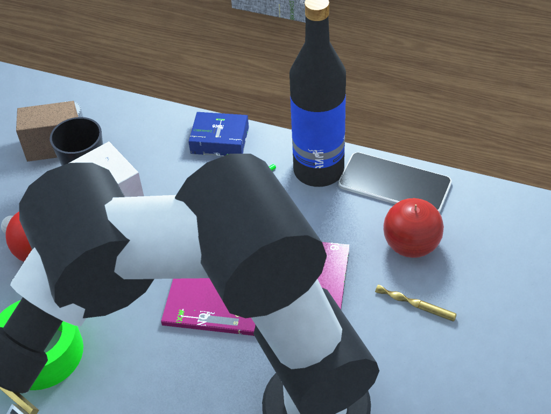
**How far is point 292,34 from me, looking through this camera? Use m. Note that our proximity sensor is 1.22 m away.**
Looks like 2.8 m.

